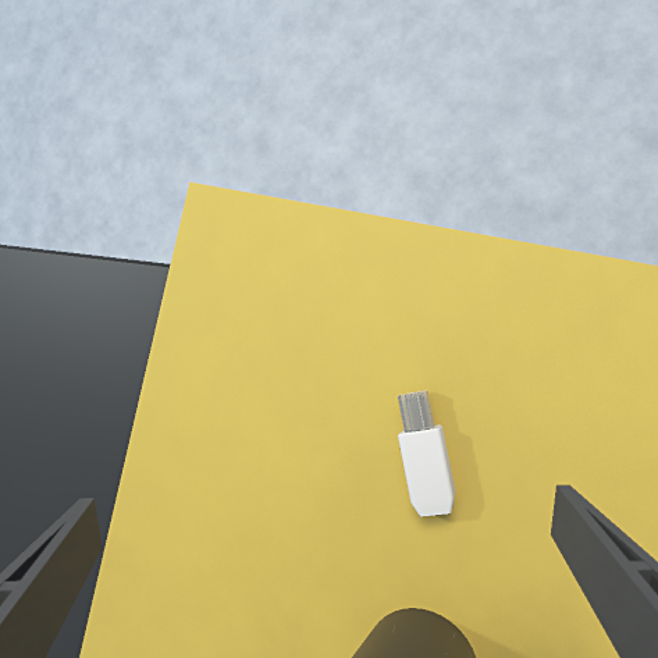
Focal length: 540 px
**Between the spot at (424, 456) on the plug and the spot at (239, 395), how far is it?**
90 mm

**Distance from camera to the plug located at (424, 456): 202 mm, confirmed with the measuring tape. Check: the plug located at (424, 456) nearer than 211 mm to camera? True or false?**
true

